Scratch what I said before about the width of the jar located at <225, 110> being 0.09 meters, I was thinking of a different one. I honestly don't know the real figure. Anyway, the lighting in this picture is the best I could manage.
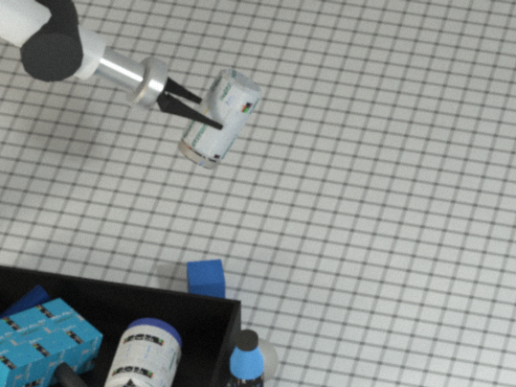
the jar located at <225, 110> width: 0.07 meters
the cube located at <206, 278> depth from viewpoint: 4.32 meters
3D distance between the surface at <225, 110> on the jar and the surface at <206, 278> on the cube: 0.24 meters
